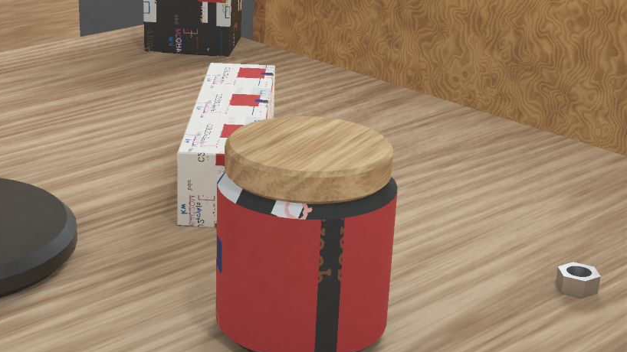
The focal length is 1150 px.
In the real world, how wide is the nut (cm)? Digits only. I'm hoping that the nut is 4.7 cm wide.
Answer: 2.1
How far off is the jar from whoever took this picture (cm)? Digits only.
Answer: 49.5
